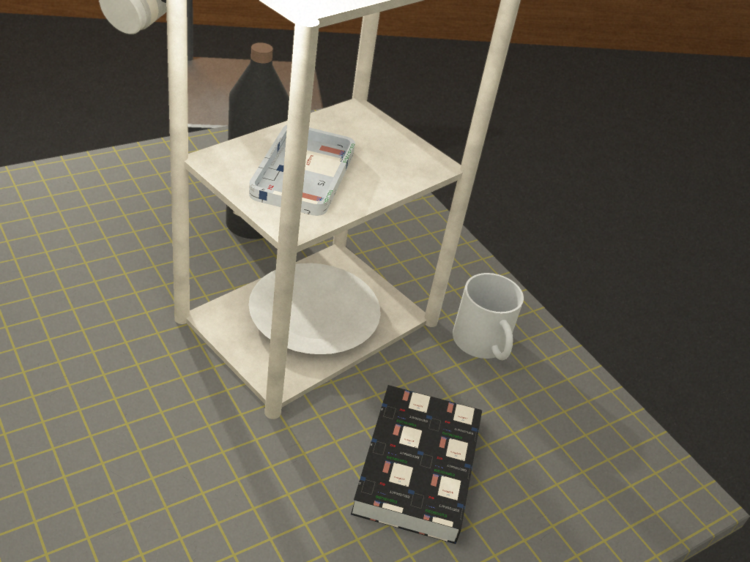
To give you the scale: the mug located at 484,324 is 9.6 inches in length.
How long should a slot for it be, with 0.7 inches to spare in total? That would be 10.3 inches.
